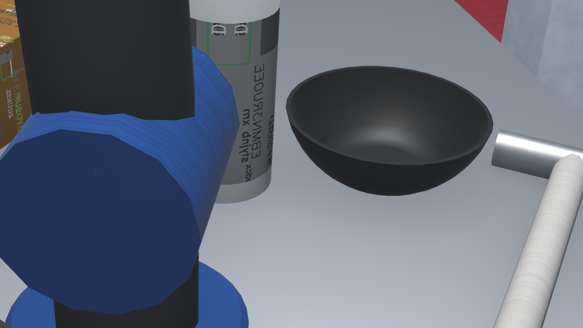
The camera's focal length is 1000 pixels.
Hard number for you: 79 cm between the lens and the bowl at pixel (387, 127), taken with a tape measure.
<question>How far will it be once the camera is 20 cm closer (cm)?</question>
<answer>59 cm</answer>
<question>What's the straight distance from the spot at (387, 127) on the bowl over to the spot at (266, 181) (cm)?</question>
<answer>12.4 cm</answer>
